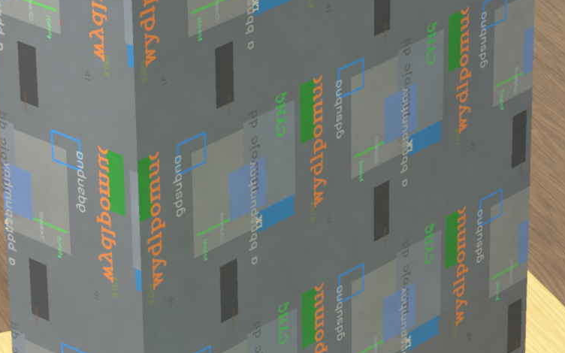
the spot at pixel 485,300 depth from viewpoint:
101 cm
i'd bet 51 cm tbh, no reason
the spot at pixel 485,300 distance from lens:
101 cm
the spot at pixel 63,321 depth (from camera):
90 cm
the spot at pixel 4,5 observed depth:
87 cm
